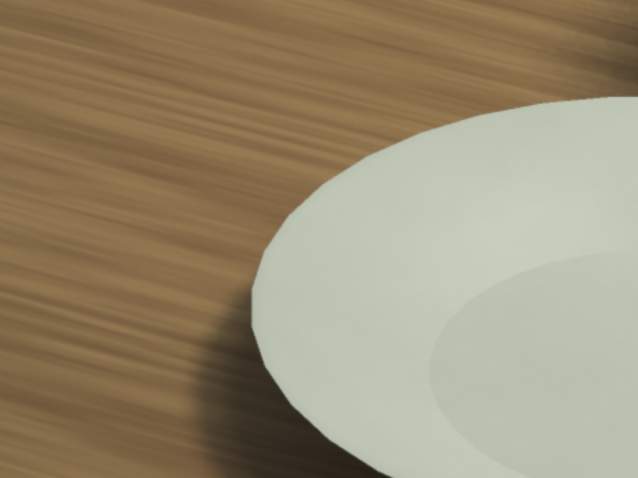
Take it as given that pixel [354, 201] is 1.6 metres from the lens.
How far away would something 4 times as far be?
6.4 metres
